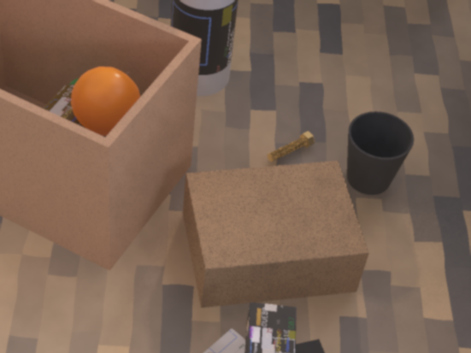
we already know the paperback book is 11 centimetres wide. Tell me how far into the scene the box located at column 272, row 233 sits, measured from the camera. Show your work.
Real size ≈ 20.4 cm
Endpoints: (188, 241), (358, 223)
Size in the image = √((358 - 188)² + (241 - 223)²) = 171 px
Focal length ≈ 1010 px
Depth = focal length × real size / size in the image = 1010 × 20.4 / 171 = 120.5 cm
